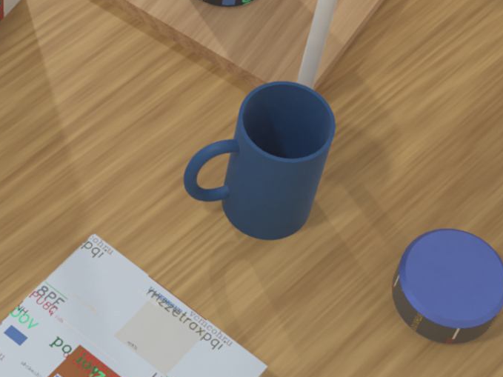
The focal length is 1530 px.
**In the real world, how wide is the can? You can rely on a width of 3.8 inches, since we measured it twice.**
3.8 inches

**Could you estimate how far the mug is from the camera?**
50.3 inches

